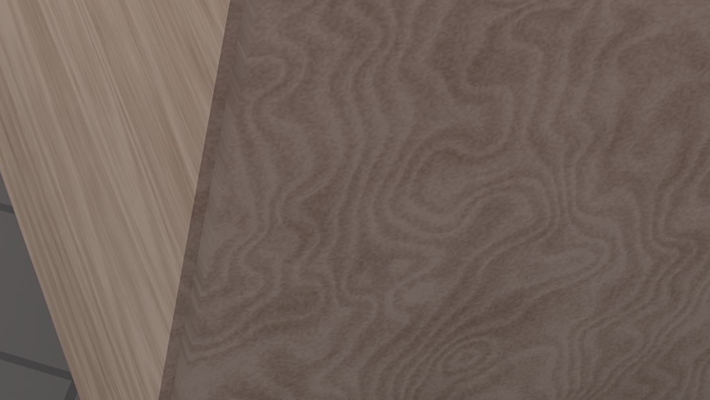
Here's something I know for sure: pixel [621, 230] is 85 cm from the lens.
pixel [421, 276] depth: 82.9 cm
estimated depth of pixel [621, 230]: 85 cm
